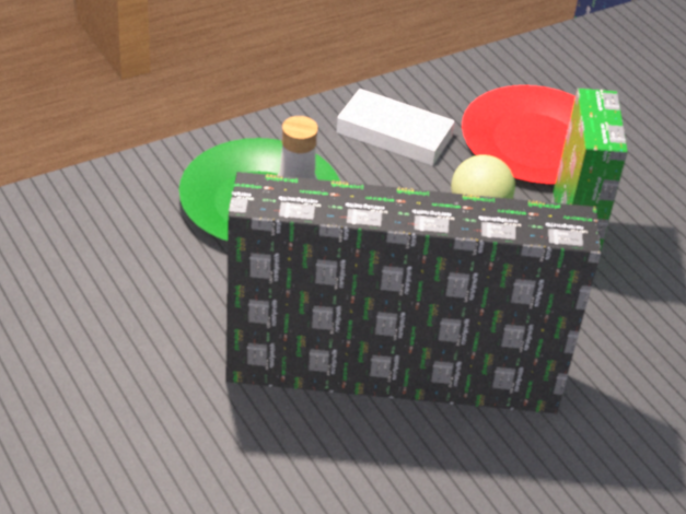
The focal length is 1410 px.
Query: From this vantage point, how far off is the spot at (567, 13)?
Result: around 11.3 ft
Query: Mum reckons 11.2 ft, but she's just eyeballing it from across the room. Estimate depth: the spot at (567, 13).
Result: around 11.3 ft
